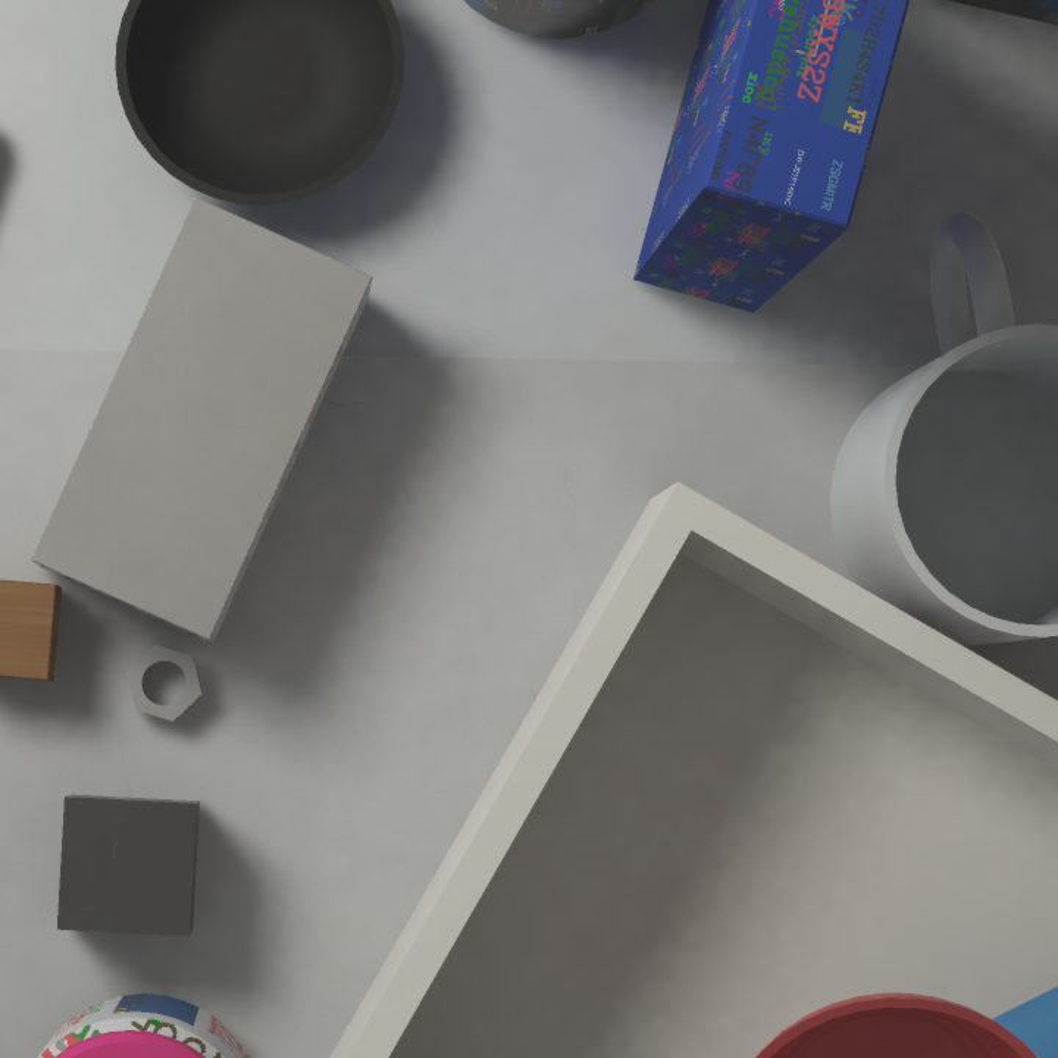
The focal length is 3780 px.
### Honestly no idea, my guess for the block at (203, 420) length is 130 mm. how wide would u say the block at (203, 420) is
54 mm

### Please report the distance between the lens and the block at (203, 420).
1032 mm

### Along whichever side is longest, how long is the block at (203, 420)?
109 mm

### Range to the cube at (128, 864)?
1037 mm

